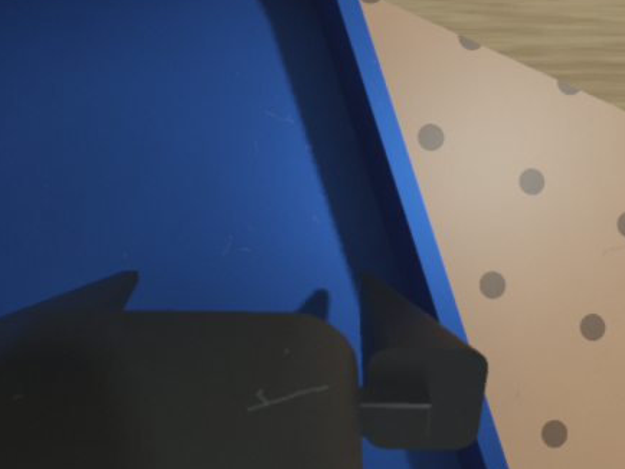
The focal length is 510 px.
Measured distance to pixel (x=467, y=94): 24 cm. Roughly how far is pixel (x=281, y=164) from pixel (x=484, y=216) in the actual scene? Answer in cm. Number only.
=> 9.8
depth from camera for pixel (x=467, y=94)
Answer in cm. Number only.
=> 24
